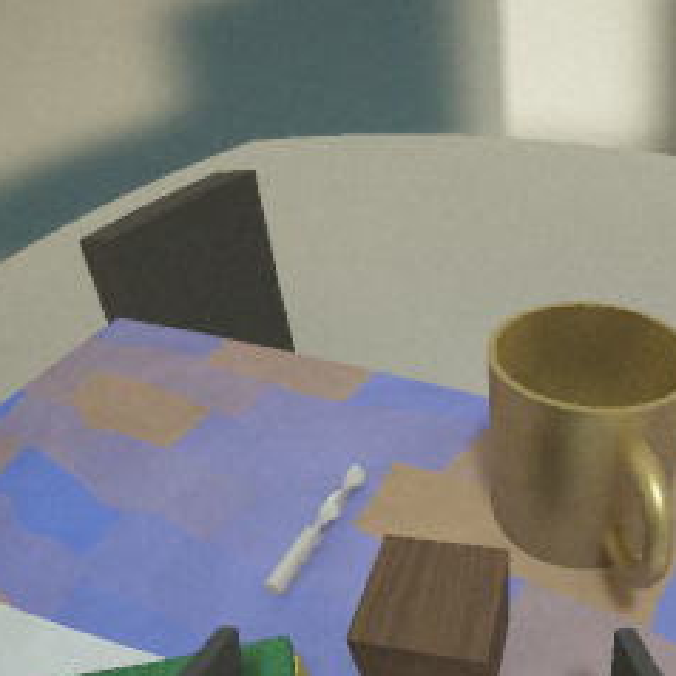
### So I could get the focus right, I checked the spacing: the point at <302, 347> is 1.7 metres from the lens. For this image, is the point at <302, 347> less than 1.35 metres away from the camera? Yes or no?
No

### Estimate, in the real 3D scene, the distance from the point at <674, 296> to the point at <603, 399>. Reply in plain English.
1.693 metres

